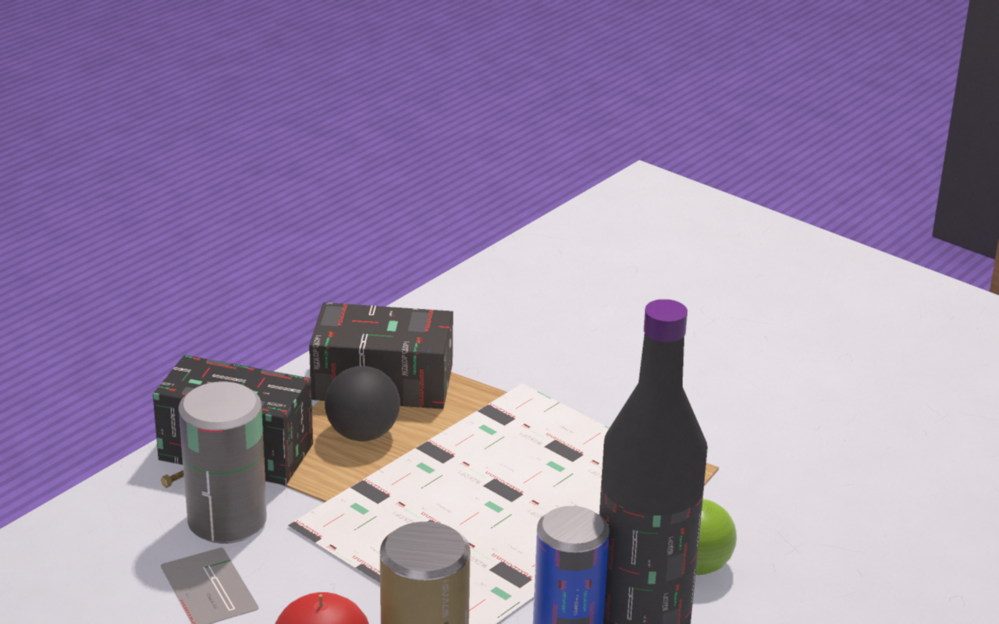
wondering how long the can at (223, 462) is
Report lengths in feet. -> 0.4 feet
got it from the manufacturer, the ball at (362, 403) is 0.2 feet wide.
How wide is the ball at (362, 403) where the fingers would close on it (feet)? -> 0.2 feet
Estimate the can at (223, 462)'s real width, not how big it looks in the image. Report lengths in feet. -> 0.2 feet
